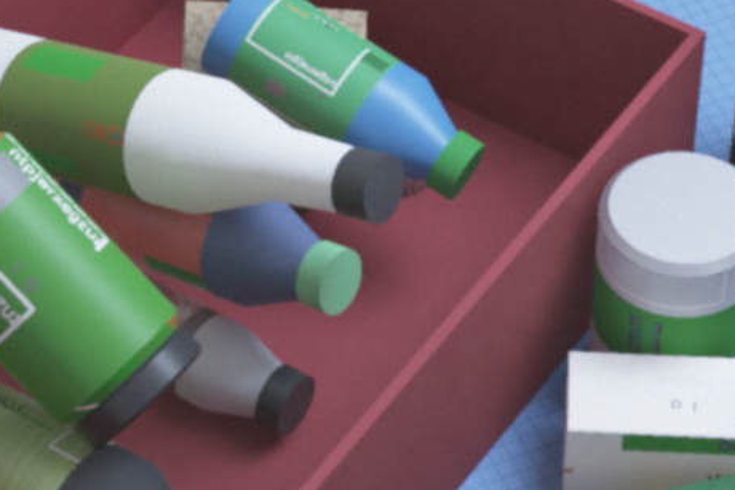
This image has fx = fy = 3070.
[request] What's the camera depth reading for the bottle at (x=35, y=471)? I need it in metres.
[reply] That's 1.29 m.
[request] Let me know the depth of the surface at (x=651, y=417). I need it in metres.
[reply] Approximately 1.34 m.
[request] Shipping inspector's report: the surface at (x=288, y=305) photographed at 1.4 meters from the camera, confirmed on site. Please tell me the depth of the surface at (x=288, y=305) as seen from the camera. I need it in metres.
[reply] I'll go with the given 1.4 m.
